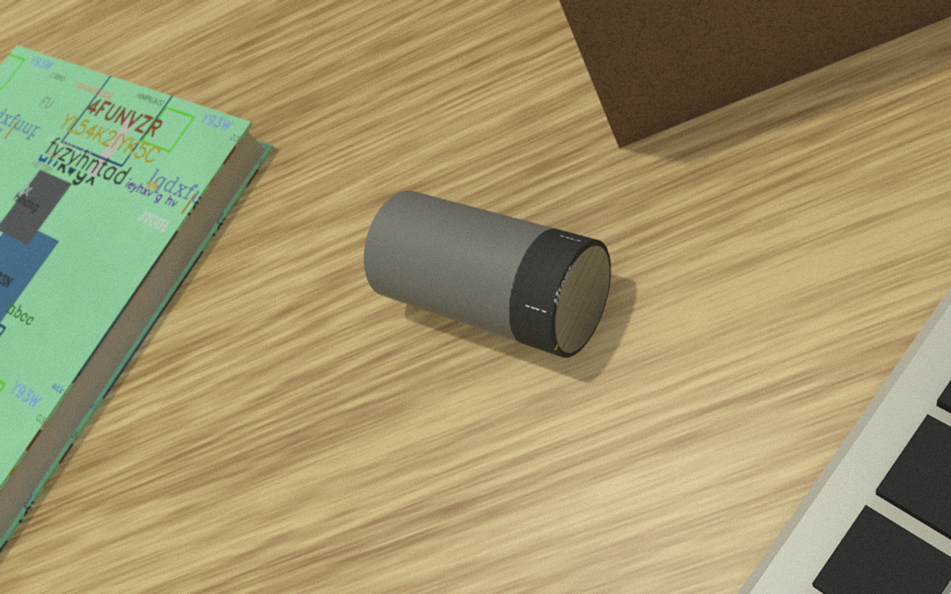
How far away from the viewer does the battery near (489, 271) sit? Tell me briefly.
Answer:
Roughly 19.4 centimeters.
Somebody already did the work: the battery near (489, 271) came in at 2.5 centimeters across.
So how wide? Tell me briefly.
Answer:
2.5 centimeters, as you mentioned.
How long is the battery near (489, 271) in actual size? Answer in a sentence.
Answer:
It's 5.5 centimeters long.
